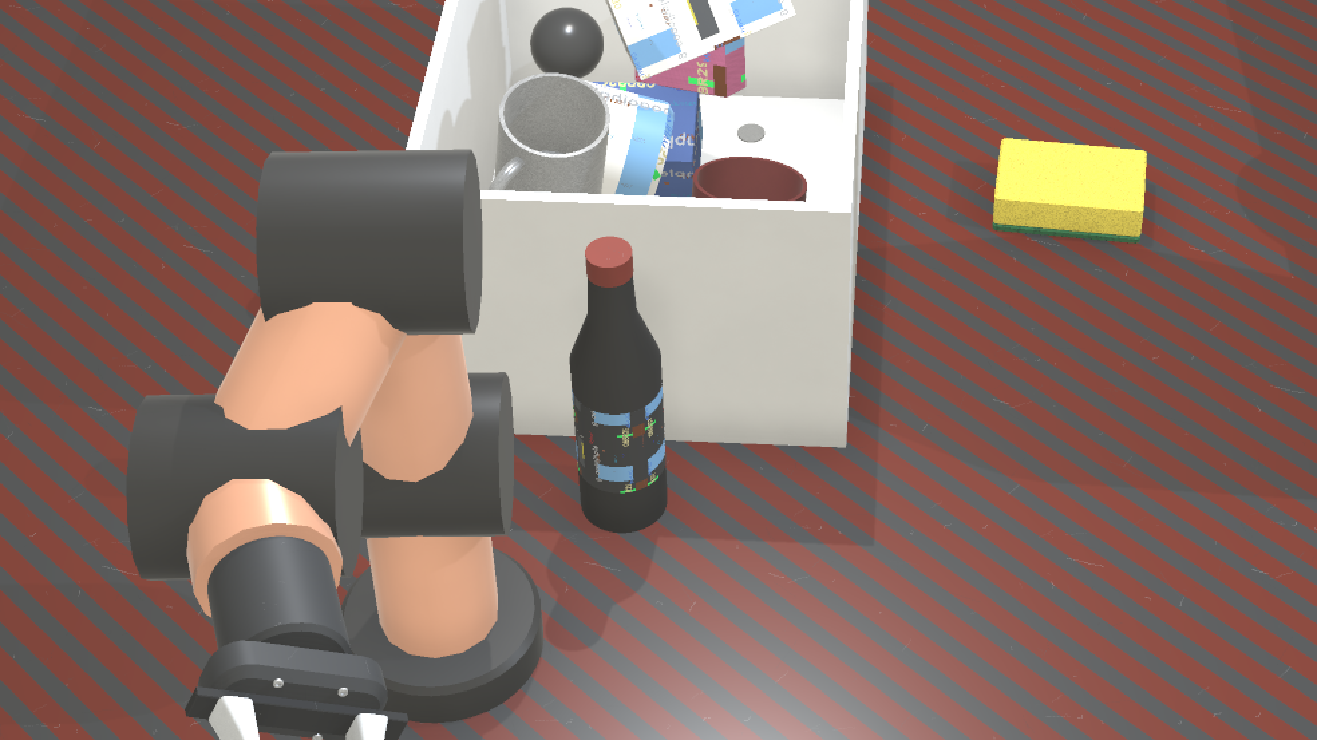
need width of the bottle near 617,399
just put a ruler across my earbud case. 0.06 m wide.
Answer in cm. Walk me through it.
Distance ≈ 167.1 cm
Opposite edges: (572, 387), (662, 382)
Size in the image = √((662 - 572)² + (387 - 382)²) = 90 px
Focal length ≈ 2560 px
Real size = distance × size in the image / focal length = 167.1 × 90 / 2560 = 5.9 cm
